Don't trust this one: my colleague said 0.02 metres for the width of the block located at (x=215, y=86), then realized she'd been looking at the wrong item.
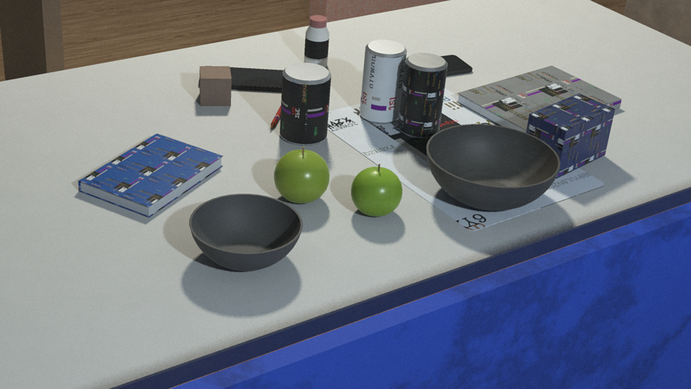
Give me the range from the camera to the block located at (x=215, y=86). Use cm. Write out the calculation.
Real span ≈ 5.1 cm
Endpoints: (199, 86), (231, 86)
Span in pixels = 231 − 199 = 32 px
Focal length ≈ 1080 px
Distance = focal length × real span / span in pixels = 1080 × 5.1 / 32 = 172.1 cm
